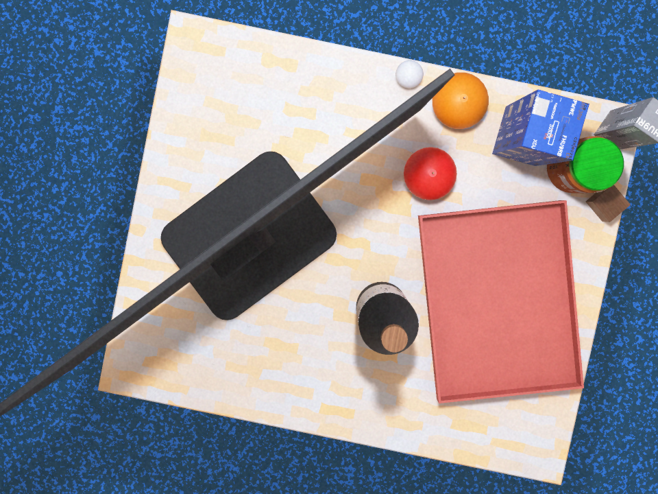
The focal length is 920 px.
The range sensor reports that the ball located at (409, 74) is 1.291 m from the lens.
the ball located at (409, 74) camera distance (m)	1.291
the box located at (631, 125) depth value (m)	1.162
